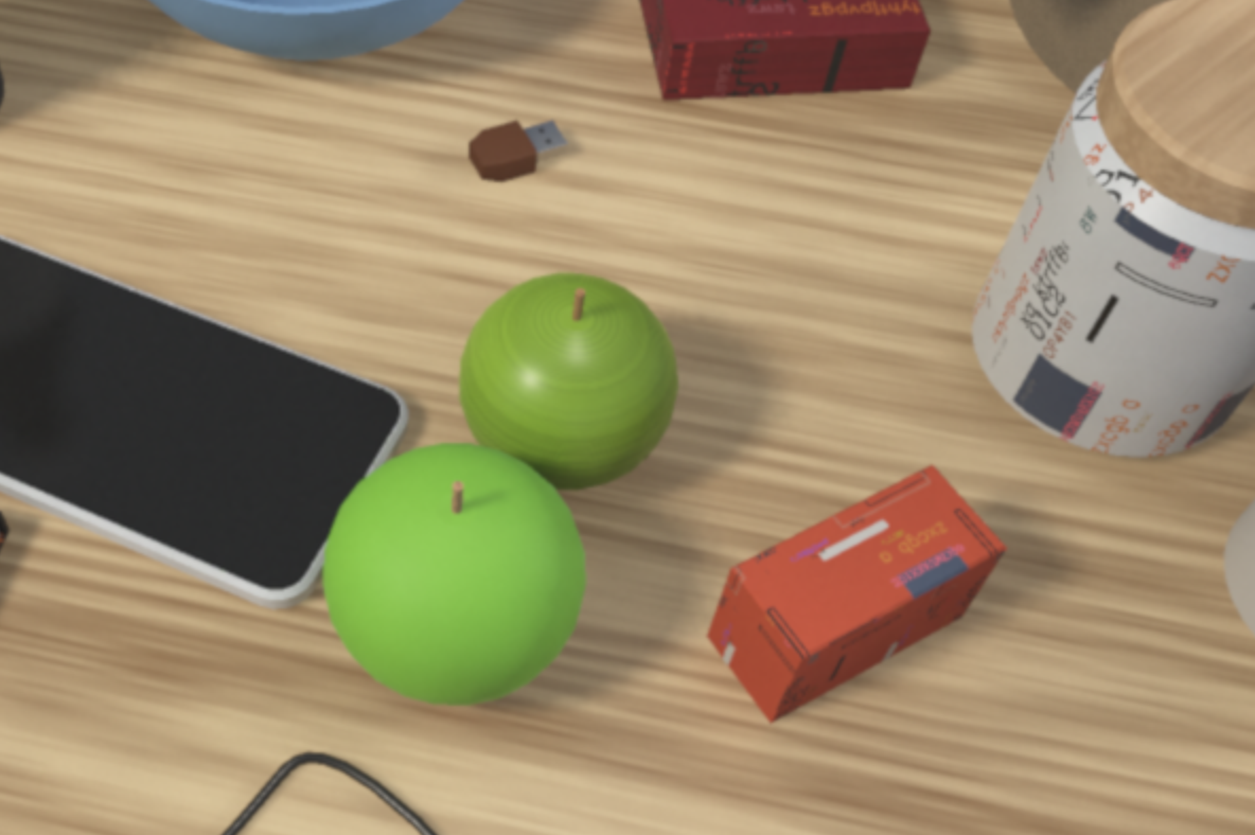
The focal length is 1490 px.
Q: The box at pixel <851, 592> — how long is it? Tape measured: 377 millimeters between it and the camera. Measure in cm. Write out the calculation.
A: Distance from the camera ≈ 37.7 cm (your figure)
Edge pixels: (724, 660), (980, 518)
Size in pixels = √((980 − 724)² + (660 − 518)²) = 293 px
Physical size = distance from the camera × size in pixels / focal length = 37.7 × 293 / 1490 = 7.4 cm
